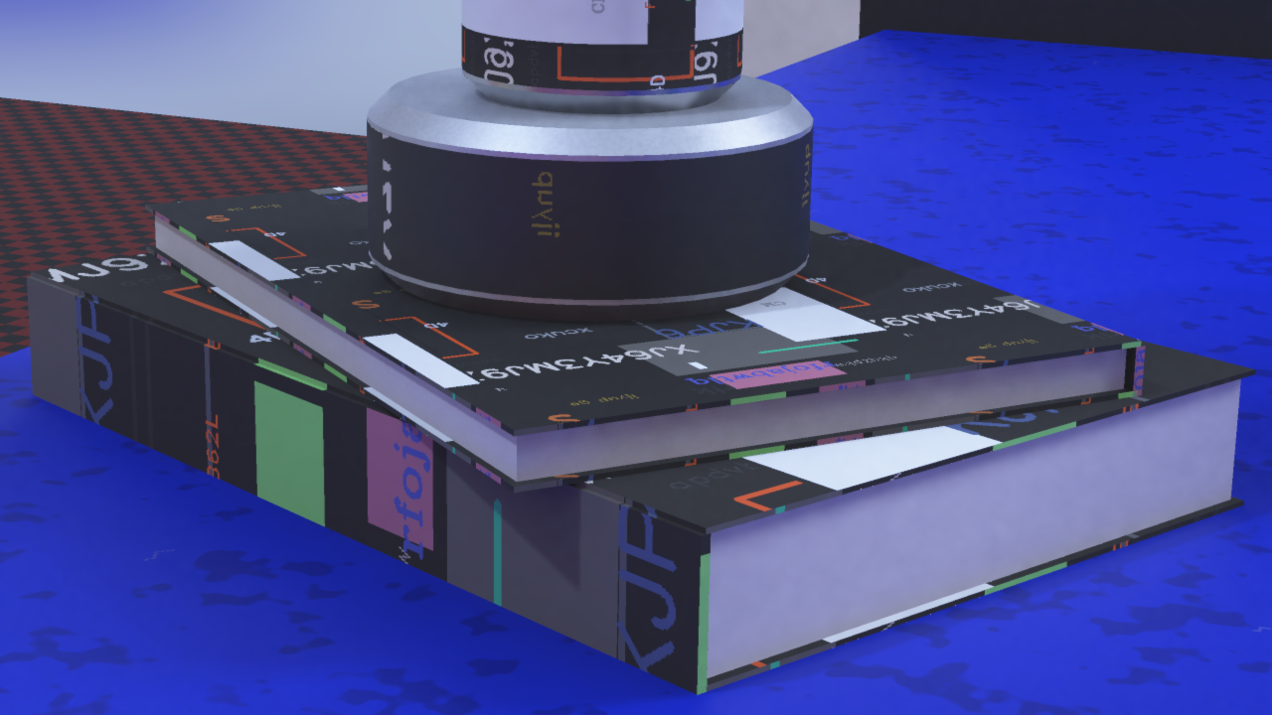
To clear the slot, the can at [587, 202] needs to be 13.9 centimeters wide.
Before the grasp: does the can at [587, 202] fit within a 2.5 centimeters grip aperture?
No
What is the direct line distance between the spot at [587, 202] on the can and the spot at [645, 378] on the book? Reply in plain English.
It's about 4.1 centimeters.
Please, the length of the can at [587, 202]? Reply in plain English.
close to 8.3 centimeters
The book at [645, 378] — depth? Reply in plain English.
It's 41.3 centimeters away.
